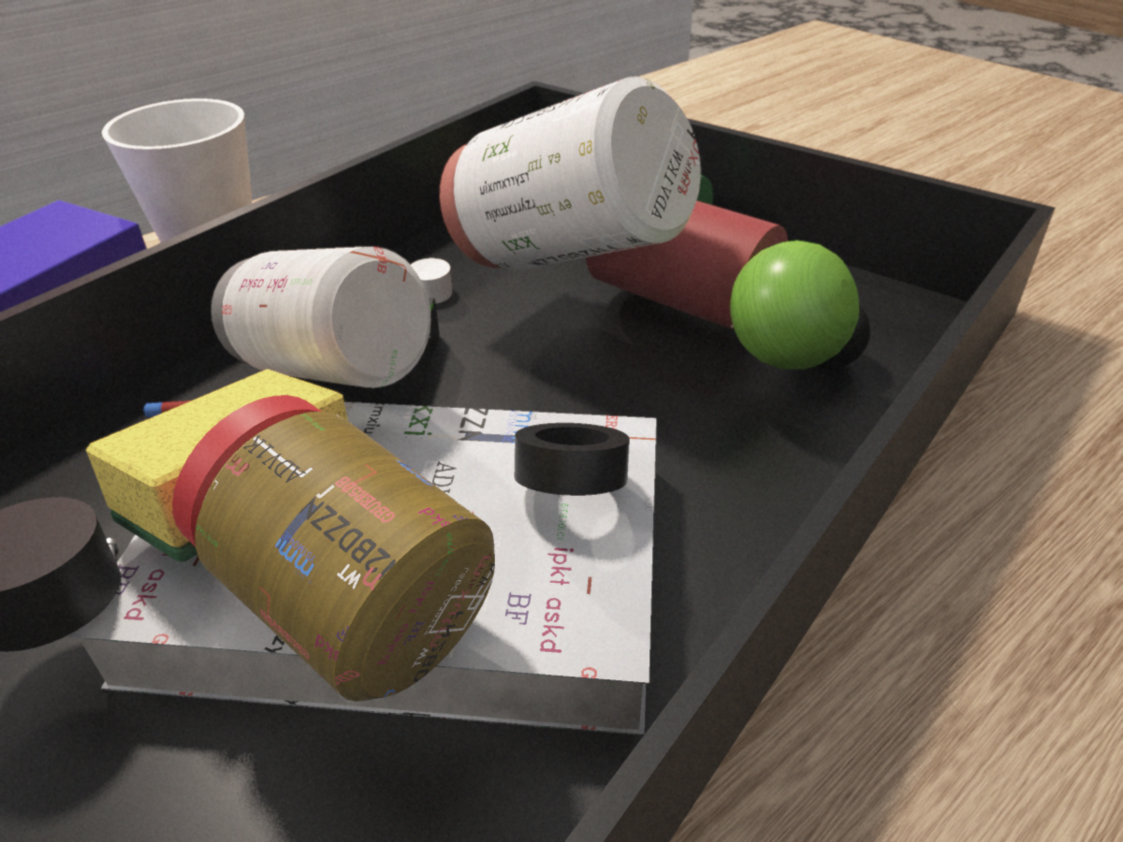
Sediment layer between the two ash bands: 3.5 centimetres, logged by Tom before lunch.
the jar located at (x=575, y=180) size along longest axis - 15.1 centimetres
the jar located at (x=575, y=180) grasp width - 7.9 centimetres
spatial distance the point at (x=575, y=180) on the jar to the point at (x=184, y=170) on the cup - 29.6 centimetres
